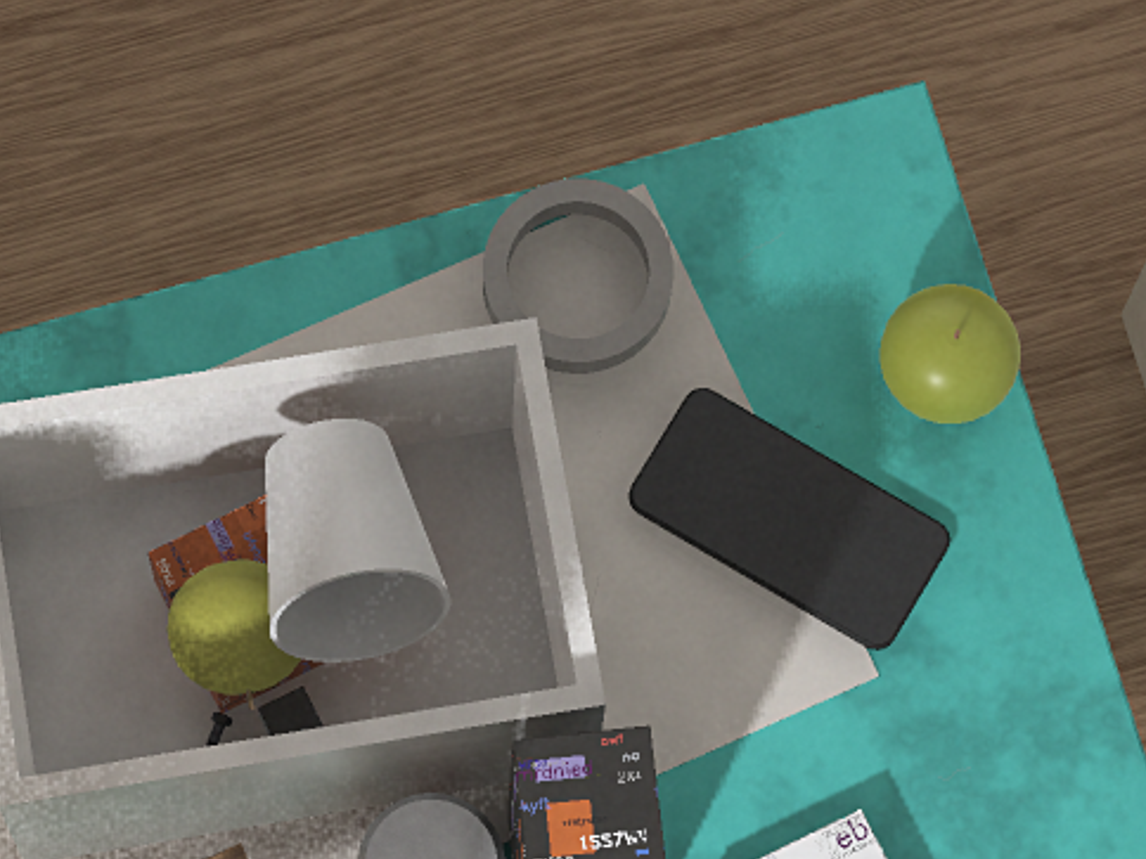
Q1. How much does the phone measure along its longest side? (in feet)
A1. 0.5ft

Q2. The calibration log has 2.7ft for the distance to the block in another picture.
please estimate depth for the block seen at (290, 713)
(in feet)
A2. 8.8ft

